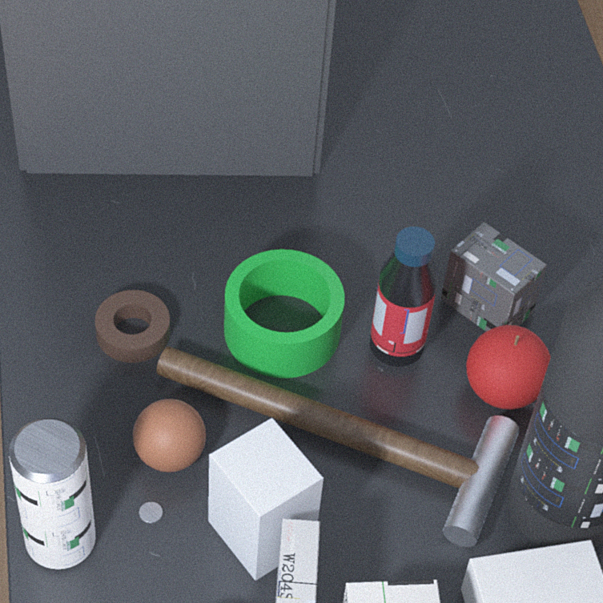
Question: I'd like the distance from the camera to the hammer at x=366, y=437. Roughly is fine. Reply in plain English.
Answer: It's 119 cm away.

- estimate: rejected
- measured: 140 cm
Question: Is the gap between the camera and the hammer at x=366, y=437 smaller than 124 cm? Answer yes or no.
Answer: no

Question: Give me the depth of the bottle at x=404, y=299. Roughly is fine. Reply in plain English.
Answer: It's 140 cm away.

